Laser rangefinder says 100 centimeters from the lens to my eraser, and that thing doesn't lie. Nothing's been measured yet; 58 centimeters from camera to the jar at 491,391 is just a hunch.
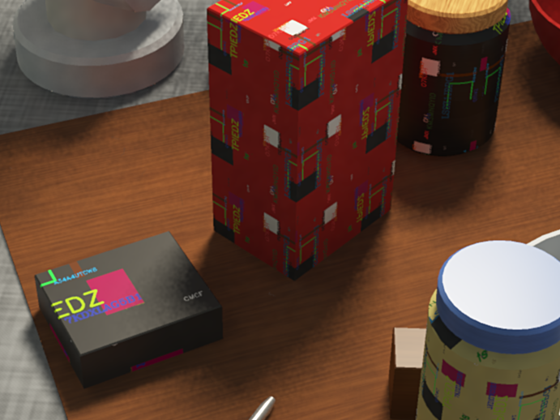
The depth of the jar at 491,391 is 58.6 centimeters.
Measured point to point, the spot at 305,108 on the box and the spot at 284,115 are 1.4 centimeters apart.
